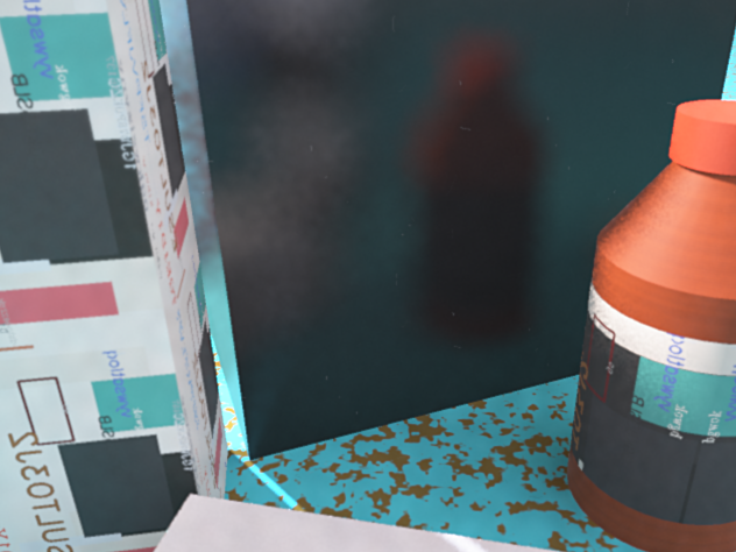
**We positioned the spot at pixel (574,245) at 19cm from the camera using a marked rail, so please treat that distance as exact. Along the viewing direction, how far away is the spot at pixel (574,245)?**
19cm, going by the figure you gave.

